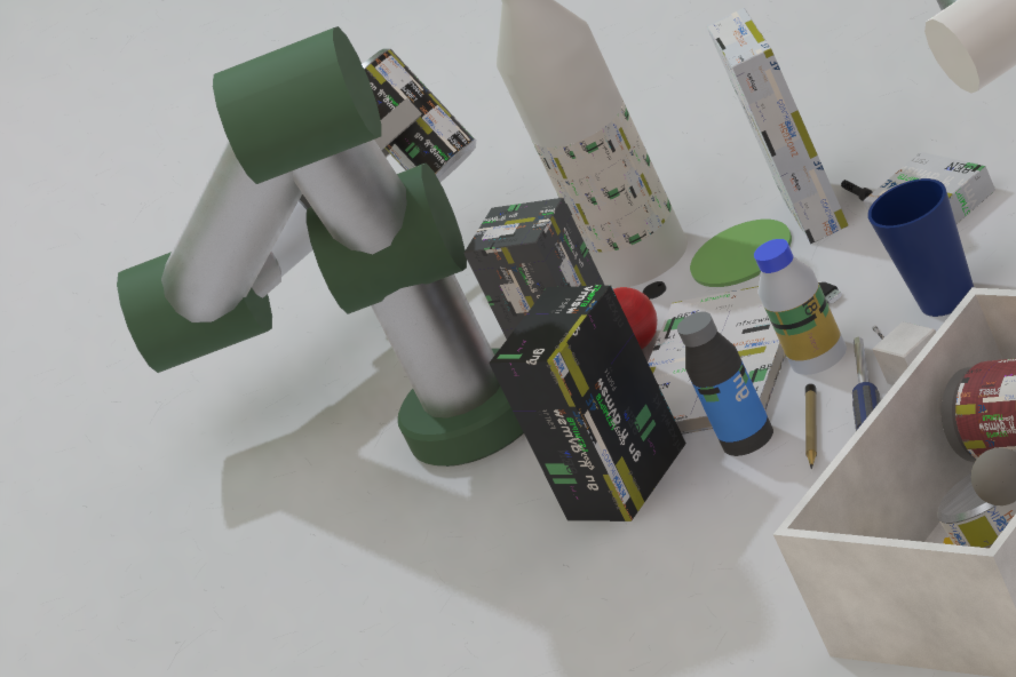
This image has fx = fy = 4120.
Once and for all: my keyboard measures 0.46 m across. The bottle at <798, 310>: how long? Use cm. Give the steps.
Distance ~ 341.0 cm
Edge pixels: (767, 241), (824, 370)
Span in the image = sqrt((824 - 767)**2 + (370 - 241)**2) = 141 px
Real span = distance * span in the image / focal length = 341.0 * 141 / 4120 = 11.7 cm
